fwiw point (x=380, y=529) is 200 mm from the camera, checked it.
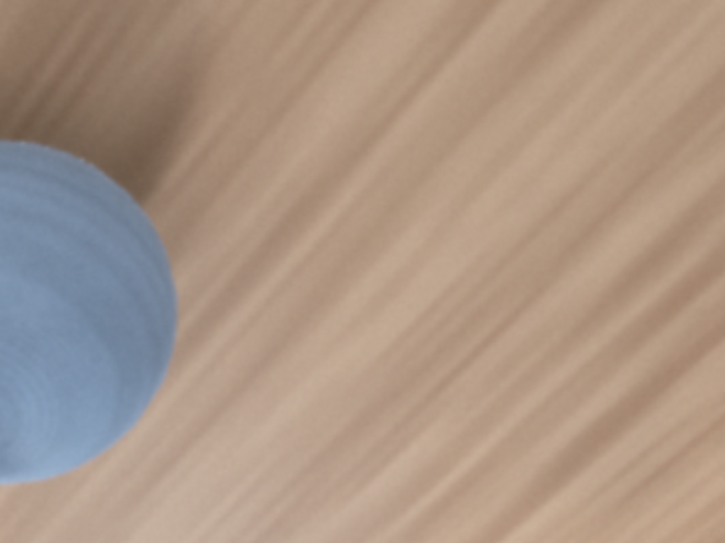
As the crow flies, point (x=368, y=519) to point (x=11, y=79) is 89 mm.
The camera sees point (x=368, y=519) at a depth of 199 mm.
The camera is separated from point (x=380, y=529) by 200 mm.
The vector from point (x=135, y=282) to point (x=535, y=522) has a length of 89 mm.
